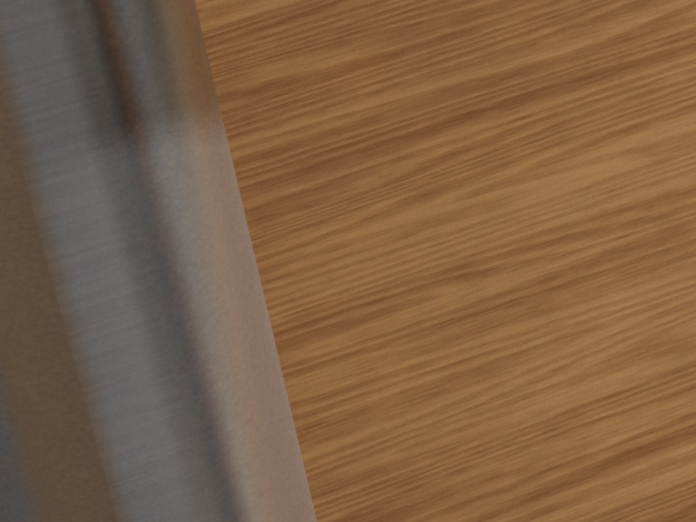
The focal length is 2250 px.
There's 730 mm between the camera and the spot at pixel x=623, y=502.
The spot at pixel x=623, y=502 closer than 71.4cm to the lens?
No.
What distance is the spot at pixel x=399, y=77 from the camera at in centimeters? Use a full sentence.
The z-distance from the camera to the spot at pixel x=399, y=77 is 90.8cm.
